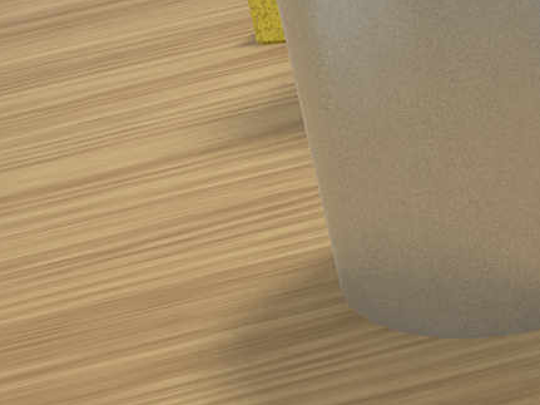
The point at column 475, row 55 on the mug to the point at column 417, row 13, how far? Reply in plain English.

1.2 cm

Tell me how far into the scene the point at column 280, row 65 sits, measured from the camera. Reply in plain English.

44.8 cm, roughly.

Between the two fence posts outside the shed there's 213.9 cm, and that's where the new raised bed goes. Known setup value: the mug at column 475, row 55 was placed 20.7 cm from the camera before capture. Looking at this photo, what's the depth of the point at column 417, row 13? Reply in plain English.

Depth: 20.6 cm.

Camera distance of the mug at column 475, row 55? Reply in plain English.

It's 20.7 cm away.

